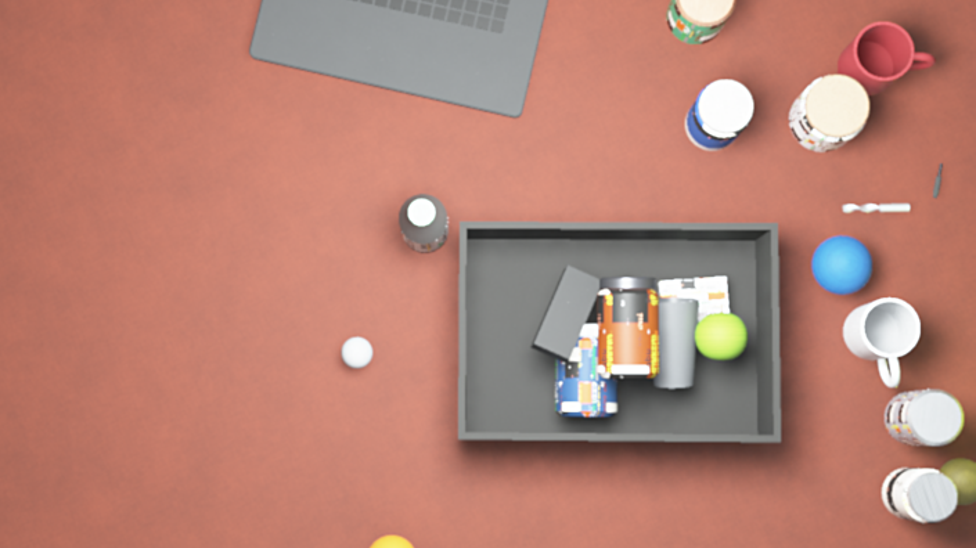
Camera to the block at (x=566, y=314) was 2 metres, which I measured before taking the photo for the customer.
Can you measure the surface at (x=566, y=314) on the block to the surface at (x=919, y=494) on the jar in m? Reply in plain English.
I get 0.44 metres.
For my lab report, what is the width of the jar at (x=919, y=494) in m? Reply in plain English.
0.06 metres
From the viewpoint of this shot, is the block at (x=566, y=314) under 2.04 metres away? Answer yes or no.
Yes
